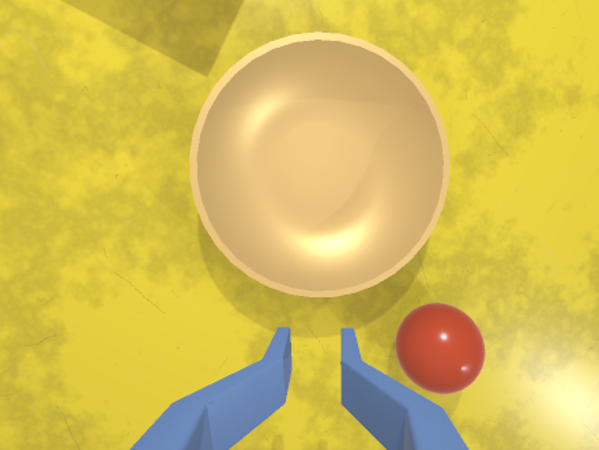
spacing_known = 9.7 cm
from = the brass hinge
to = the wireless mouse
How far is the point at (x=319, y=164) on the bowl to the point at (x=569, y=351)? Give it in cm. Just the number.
18.4
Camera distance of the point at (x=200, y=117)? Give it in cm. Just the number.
16.7
